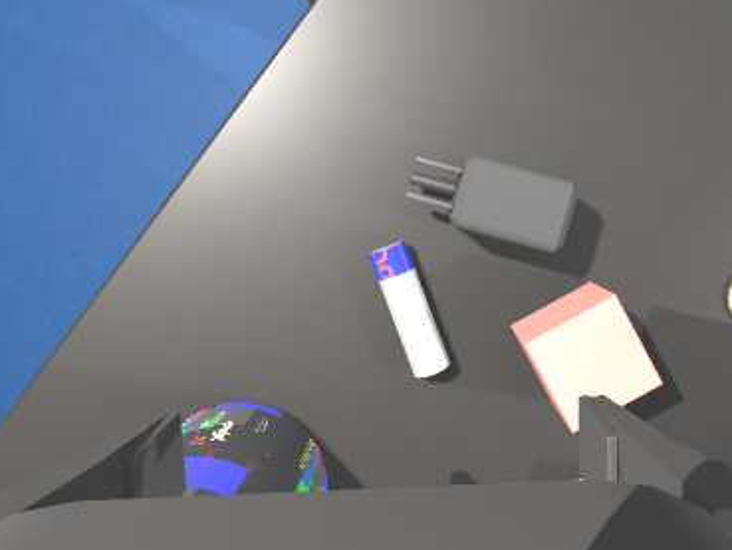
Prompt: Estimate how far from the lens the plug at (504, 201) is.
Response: Roughly 22.9 centimetres

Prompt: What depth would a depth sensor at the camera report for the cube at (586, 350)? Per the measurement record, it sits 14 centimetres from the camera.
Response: 14 centimetres

